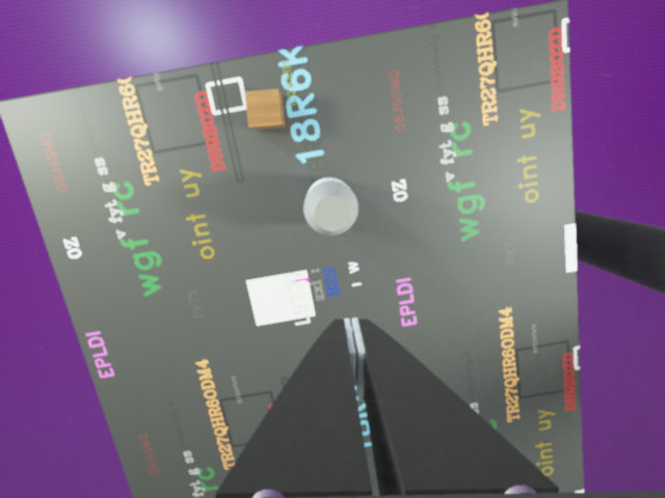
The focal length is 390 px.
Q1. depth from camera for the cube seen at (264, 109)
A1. Its depth is about 38.3 cm.

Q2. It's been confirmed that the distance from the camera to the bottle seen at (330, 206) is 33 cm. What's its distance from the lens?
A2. The depth is 33 cm.

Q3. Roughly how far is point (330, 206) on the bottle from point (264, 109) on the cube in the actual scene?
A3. I get 13.6 cm.

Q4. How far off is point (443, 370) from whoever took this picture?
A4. The depth is 49.6 cm.

